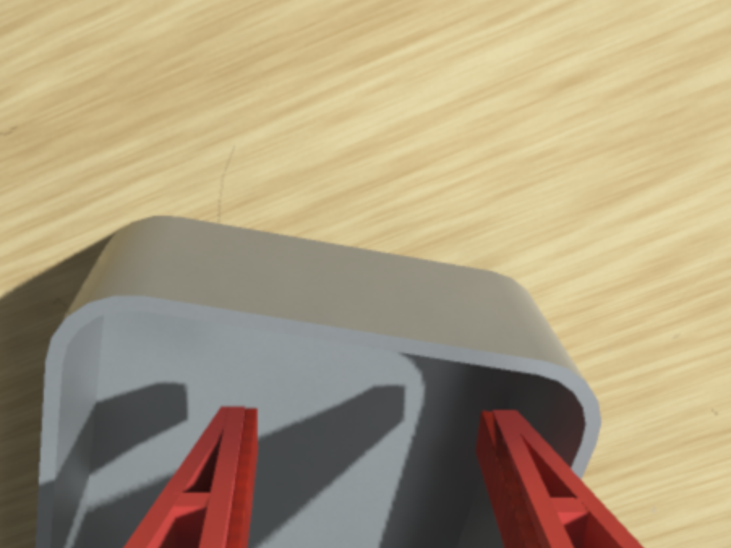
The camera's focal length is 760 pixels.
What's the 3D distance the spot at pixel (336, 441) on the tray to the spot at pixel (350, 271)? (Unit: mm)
Approx. 42 mm

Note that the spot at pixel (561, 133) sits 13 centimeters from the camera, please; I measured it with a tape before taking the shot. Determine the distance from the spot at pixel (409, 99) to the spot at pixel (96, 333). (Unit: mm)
Approx. 66 mm

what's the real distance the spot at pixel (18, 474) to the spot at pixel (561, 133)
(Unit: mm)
Approx. 122 mm

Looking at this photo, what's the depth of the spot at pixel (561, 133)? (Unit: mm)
130 mm

